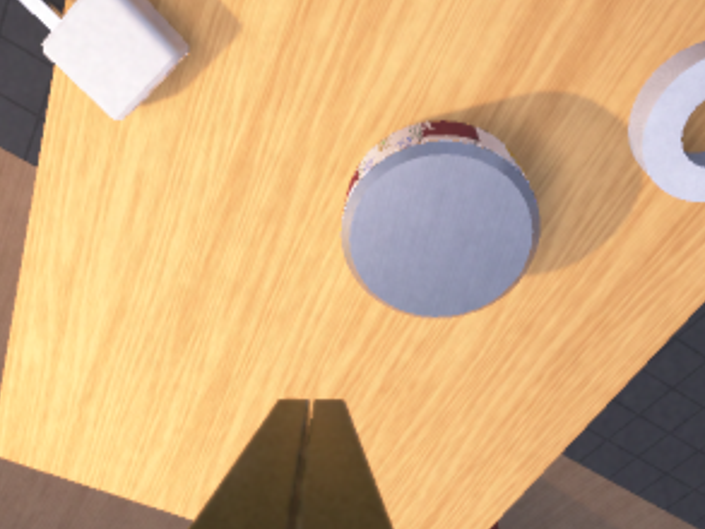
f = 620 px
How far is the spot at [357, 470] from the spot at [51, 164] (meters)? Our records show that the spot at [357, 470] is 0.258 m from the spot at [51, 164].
0.258 m.
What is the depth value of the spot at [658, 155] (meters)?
0.254 m.
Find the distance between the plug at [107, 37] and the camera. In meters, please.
0.245 m.
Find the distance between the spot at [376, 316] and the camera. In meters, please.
0.325 m.
